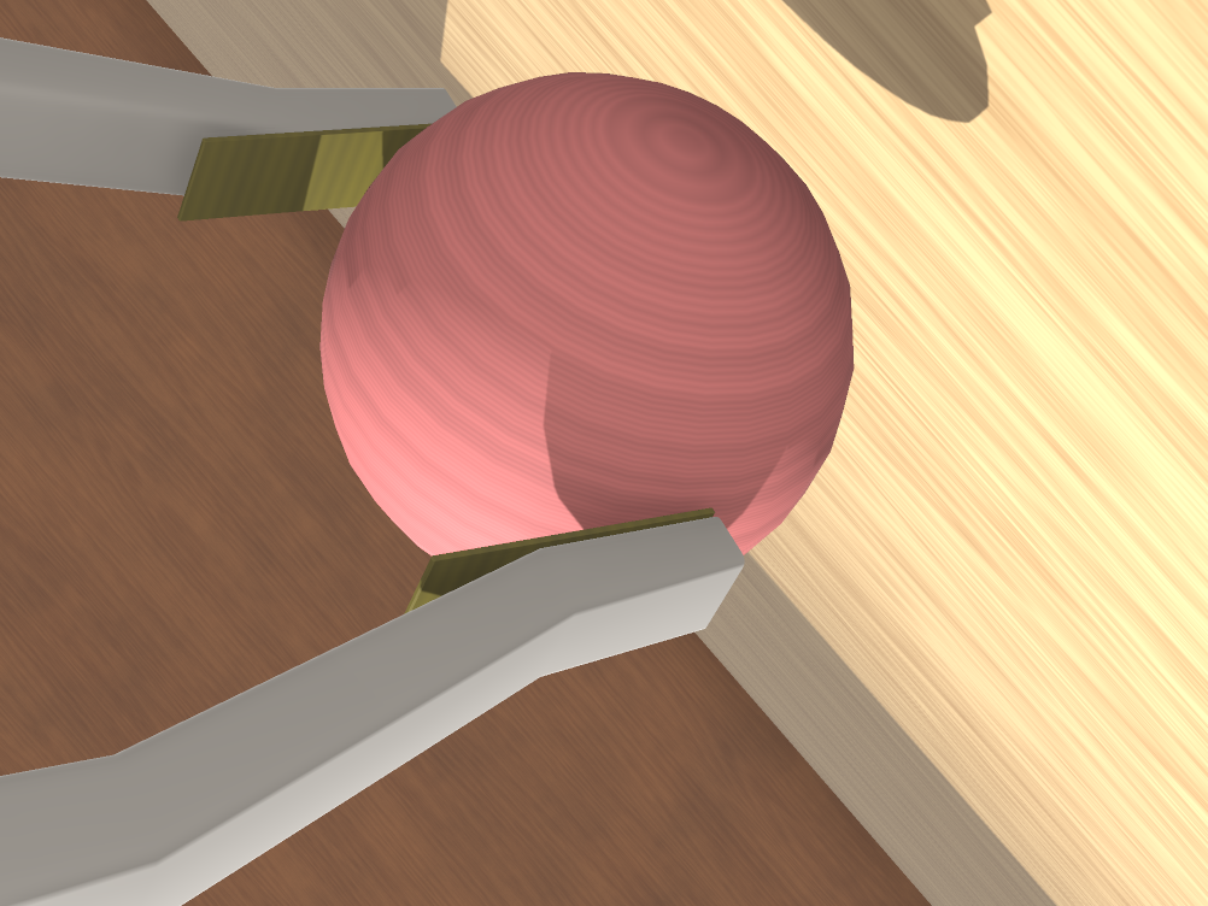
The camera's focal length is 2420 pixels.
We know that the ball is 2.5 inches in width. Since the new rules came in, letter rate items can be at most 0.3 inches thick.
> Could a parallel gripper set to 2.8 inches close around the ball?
yes
